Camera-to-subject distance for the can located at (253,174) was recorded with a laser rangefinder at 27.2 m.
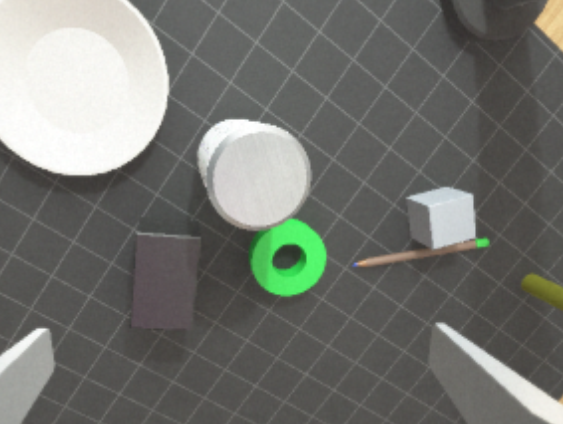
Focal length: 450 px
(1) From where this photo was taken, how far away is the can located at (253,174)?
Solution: That 27.2 m doesn't fit this picture. I'd estimate 27.2 cm.
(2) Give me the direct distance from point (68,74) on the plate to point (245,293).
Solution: Approximately 24.2 cm.
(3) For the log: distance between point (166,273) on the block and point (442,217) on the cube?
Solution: My estimate is 24 cm.
